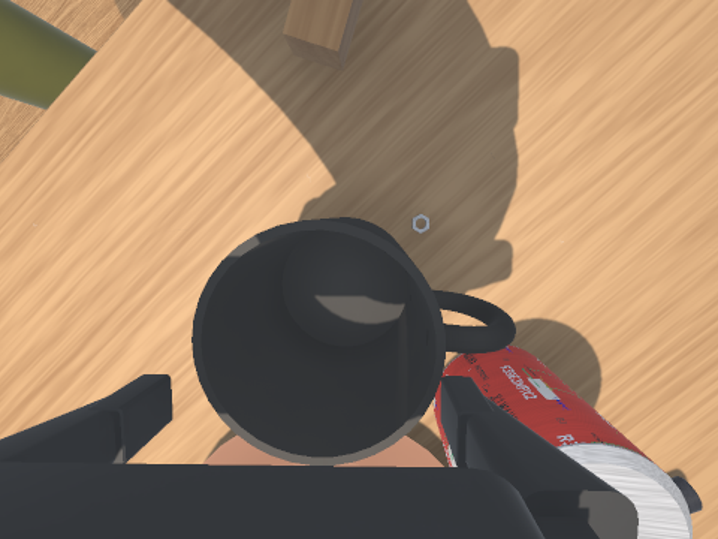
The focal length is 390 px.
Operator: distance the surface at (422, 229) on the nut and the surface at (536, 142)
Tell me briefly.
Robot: Around 80 millimetres, point to point.
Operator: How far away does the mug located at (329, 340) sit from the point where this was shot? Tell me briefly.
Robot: Estimated at 234 millimetres.
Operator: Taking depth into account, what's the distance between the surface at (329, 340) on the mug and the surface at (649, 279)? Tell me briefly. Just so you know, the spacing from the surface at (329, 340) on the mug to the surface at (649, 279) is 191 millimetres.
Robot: 191 millimetres
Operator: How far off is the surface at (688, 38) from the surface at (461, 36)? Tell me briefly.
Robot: Straight line: 121 millimetres.
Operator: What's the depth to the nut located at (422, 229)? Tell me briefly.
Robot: 220 millimetres.
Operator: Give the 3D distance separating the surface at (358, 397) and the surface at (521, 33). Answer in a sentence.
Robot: It comes to 207 millimetres.
